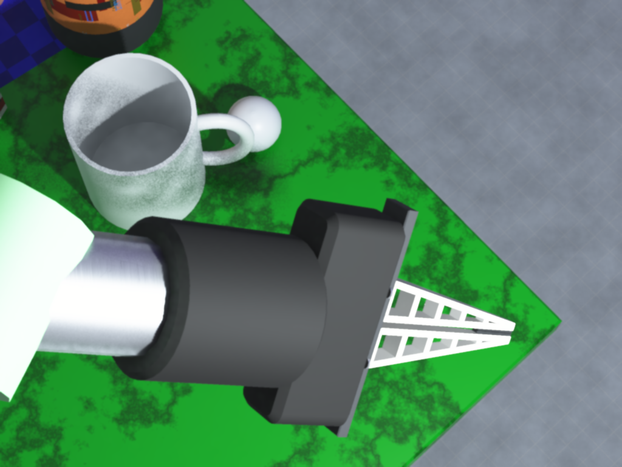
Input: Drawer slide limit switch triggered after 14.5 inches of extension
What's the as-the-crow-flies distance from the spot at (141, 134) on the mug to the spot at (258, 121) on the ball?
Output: 3.6 inches
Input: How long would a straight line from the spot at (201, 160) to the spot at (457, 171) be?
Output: 40 inches
